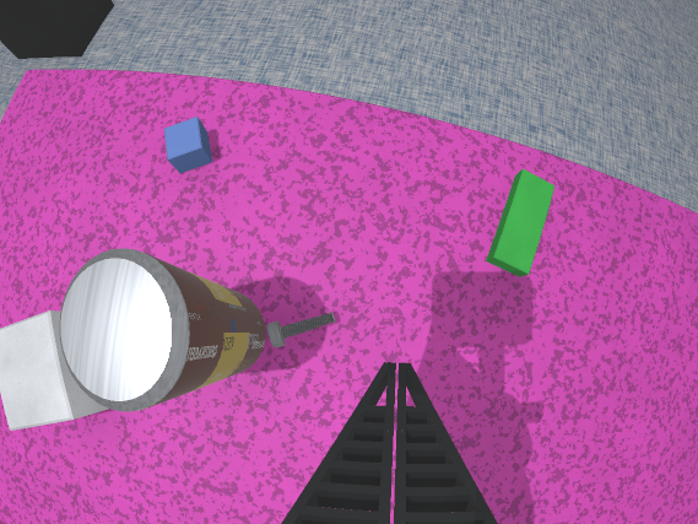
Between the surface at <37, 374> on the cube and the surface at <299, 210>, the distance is 0.196 m.
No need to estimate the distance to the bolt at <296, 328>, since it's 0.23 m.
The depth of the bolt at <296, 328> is 0.23 m.
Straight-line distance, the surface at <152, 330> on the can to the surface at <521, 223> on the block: 0.22 m.
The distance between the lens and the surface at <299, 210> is 0.253 m.
